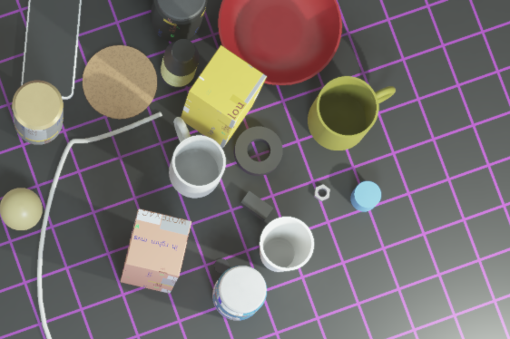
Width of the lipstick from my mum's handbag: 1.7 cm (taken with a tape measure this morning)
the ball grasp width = 6 cm
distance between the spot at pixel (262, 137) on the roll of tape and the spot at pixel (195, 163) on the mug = 10 cm
